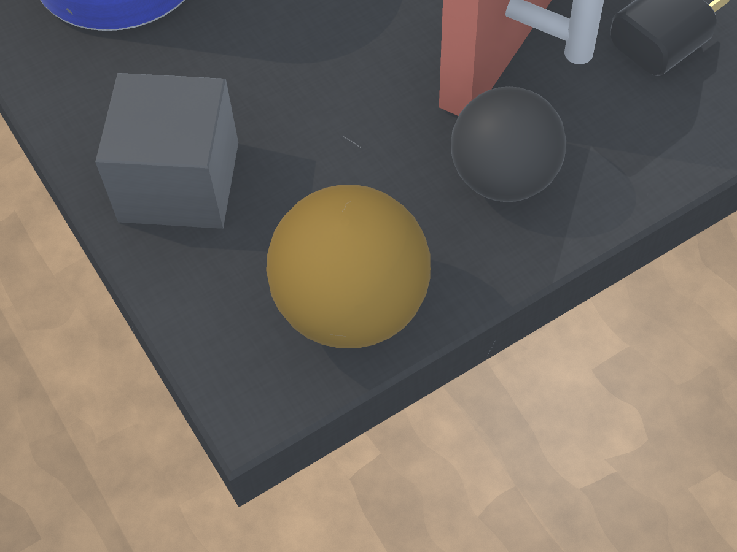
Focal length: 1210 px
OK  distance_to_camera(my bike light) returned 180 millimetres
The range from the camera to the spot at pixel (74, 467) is 1371 millimetres.
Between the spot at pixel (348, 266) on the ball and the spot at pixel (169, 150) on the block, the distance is 87 millimetres.
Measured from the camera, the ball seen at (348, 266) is 391 millimetres away.
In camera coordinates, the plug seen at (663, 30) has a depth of 480 millimetres.
